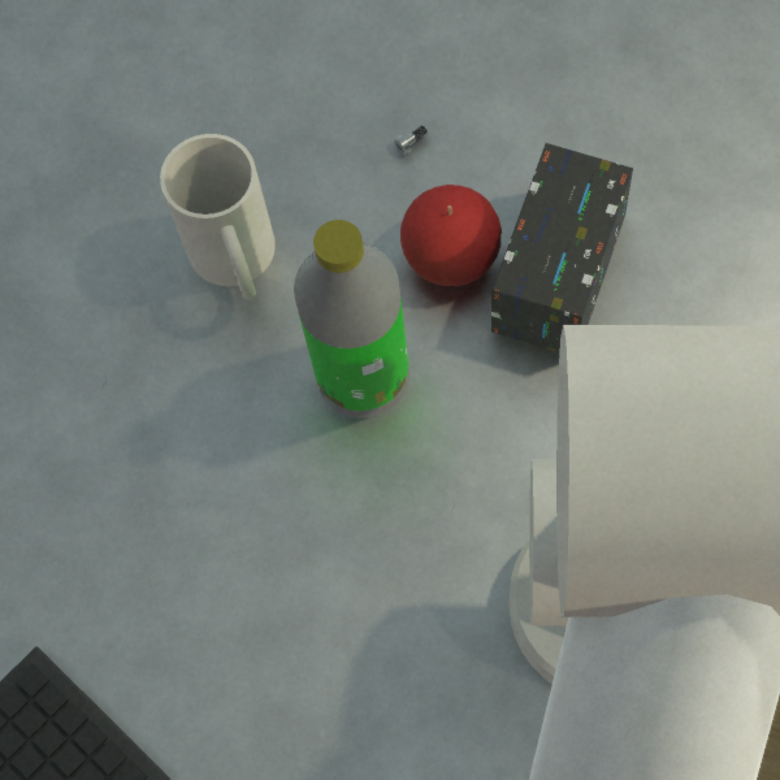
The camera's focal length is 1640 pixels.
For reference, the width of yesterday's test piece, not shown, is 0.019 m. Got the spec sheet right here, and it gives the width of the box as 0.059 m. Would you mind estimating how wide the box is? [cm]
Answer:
5.9 centimeters wide.
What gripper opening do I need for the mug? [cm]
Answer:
5.2 centimeters wide.
